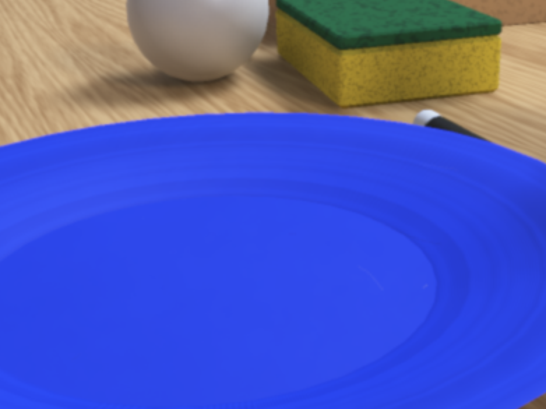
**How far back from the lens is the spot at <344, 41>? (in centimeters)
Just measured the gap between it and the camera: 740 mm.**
The depth of the spot at <344, 41> is 74 centimeters.

